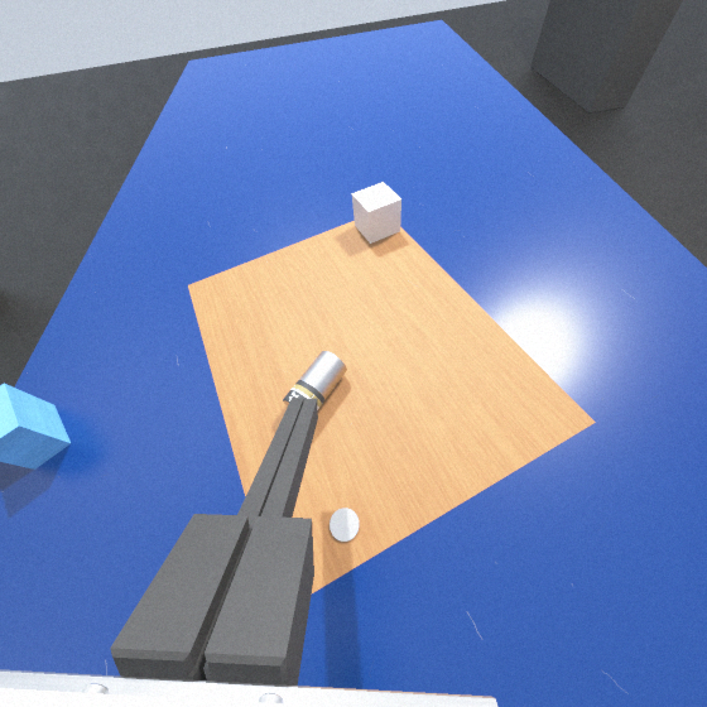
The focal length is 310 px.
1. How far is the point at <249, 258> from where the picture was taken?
about 35.3 centimeters
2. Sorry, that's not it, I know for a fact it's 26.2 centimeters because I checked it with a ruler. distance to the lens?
26.2 centimeters
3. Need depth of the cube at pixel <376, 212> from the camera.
about 23.7 centimeters
